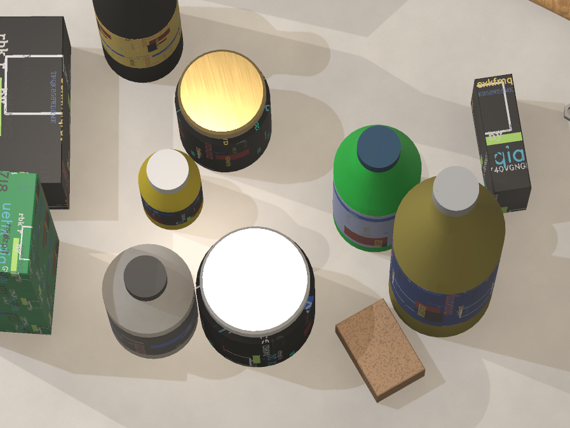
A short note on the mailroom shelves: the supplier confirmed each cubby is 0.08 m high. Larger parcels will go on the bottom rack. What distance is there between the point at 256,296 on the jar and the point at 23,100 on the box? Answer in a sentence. A string stretched from the point at 256,296 on the jar to the point at 23,100 on the box would measure 0.23 m.
